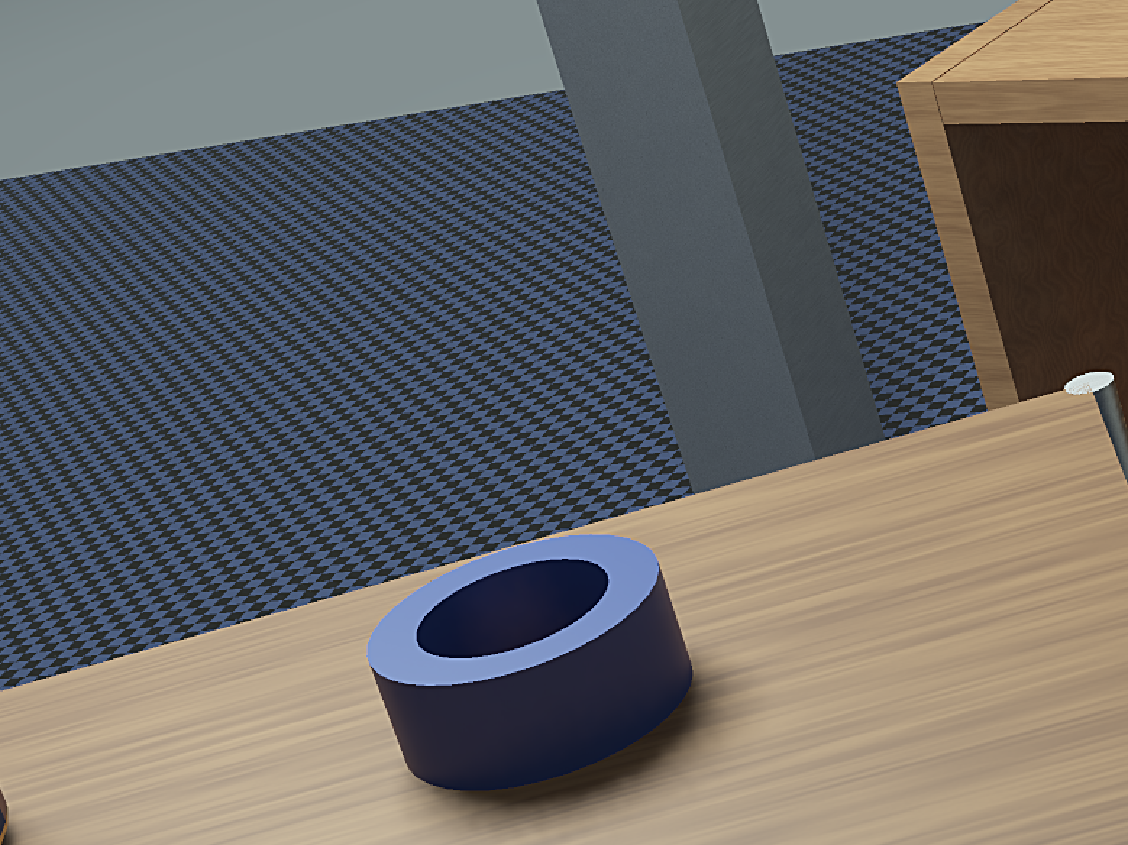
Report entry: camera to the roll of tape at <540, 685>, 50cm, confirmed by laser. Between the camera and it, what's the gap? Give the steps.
Distance from the camera = 50.0 cm (given)
Answer: 50.0 cm
